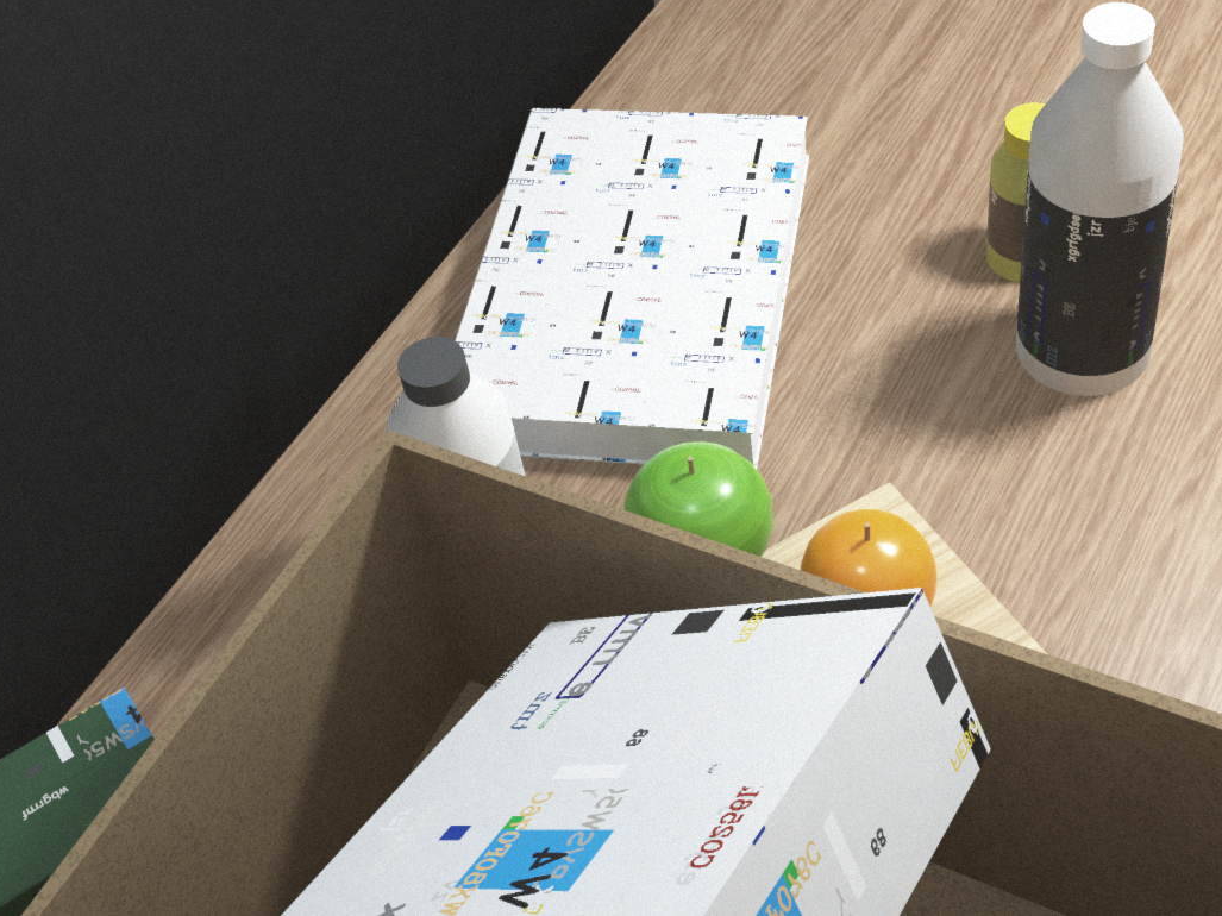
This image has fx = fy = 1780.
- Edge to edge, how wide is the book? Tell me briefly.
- Just about 6.5in.
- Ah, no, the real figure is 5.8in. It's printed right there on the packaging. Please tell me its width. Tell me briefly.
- That's given as 5.8in.
